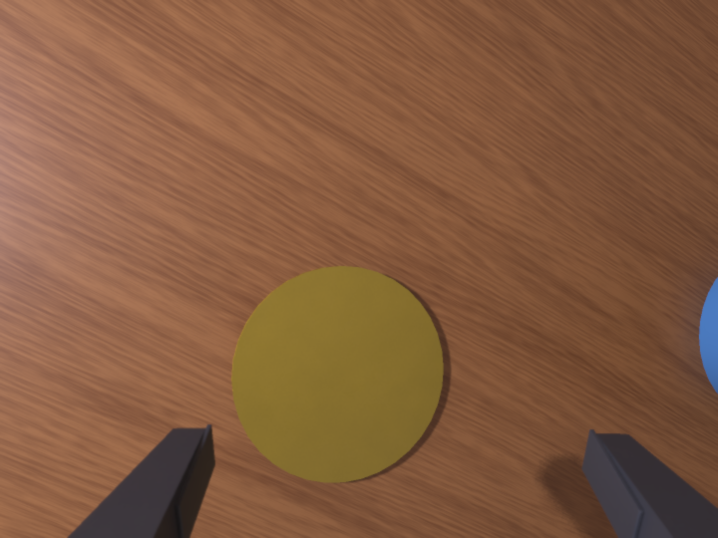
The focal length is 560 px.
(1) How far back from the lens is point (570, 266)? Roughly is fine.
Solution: 11 inches
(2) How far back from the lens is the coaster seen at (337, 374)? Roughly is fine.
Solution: 9 inches
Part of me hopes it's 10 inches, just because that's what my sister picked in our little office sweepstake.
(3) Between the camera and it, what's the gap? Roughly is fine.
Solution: 9 inches
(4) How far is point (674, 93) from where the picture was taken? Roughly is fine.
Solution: 11 inches
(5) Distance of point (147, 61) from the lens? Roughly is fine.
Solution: 9 inches
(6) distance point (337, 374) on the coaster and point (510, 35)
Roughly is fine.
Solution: 7 inches
